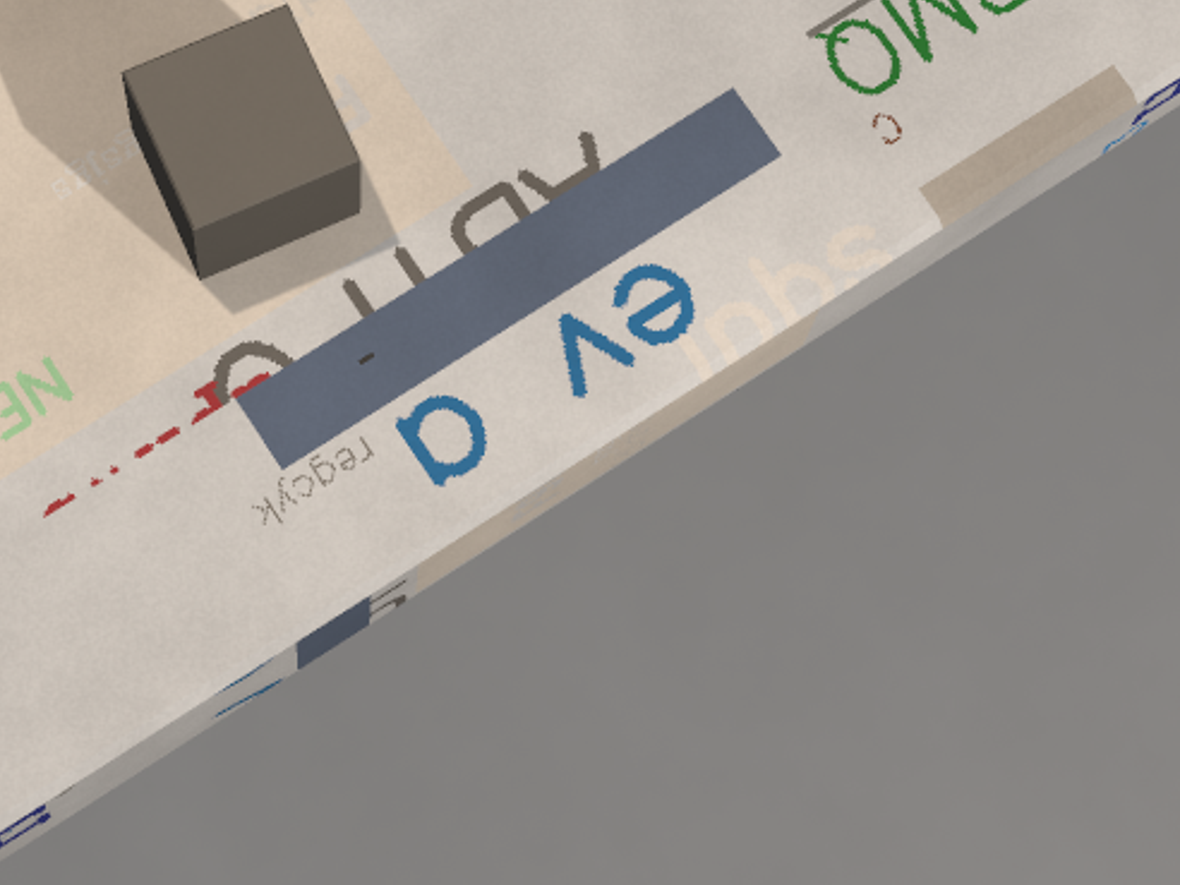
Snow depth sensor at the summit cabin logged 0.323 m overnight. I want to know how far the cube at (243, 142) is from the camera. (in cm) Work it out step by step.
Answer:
Physical size ≈ 3.2 cm
Edges: (153, 179), (332, 103)
Size in the image = √((332 - 153)² + (179 - 103)²) = 194 px
Focal length ≈ 3670 px
Depth = focal length × physical size / size in the image = 3670 × 3.2 / 194 = 60.5 cm
